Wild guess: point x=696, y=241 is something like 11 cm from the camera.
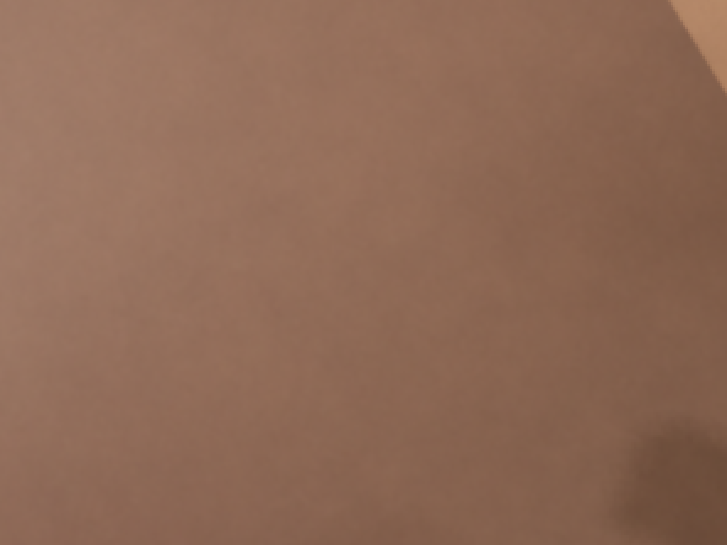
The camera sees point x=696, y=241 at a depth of 30 cm.
